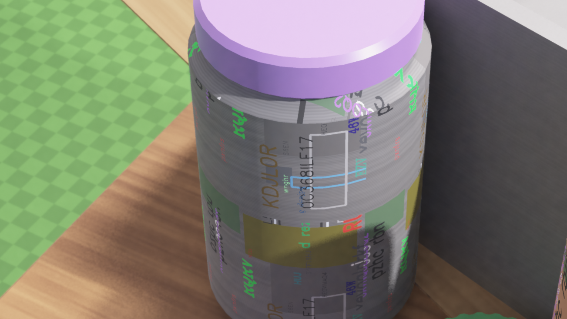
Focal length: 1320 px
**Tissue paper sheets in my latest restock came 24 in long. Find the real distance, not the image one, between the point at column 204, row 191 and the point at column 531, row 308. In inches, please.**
Around 4.7 in

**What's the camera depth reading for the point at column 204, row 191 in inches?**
Around 16.8 in

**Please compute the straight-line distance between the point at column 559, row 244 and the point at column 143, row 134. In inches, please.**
Around 60.1 in

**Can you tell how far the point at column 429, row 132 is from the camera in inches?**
Around 17.6 in

